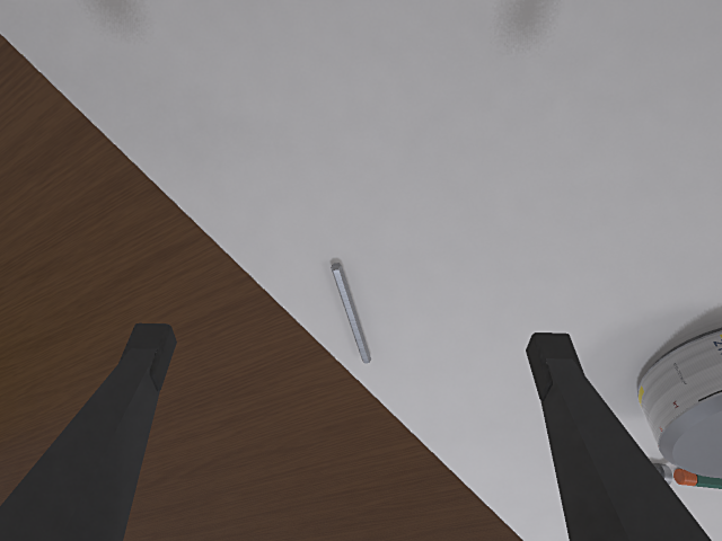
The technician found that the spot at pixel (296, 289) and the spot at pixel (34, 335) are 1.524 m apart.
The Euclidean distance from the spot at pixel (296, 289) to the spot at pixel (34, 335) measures 1.524 m.
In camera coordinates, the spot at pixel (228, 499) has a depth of 2.244 m.
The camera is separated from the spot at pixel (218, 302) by 1.333 m.
